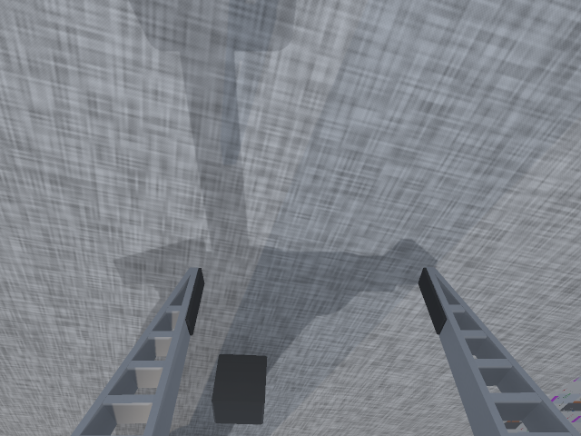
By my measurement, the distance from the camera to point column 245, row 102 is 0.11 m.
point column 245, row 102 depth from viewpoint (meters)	0.11
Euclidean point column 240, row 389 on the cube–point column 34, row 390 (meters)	0.15
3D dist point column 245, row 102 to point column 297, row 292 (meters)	0.094
